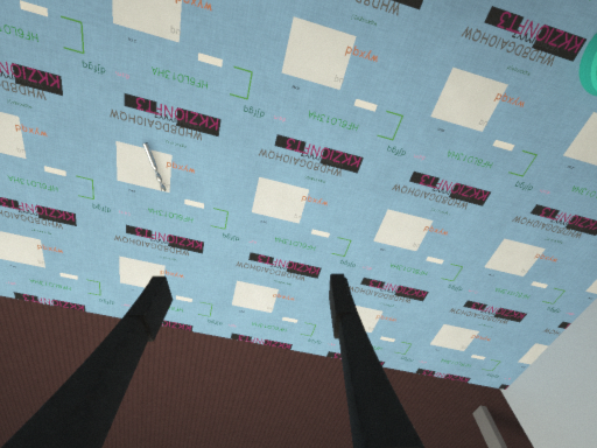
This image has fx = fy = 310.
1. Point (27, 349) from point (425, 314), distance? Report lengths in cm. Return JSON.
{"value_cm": 242.6}
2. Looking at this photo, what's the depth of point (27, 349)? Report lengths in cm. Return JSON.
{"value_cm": 191.7}
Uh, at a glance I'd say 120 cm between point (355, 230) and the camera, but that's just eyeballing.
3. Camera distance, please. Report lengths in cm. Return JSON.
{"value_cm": 46.9}
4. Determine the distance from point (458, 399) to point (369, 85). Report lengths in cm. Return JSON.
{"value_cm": 245.3}
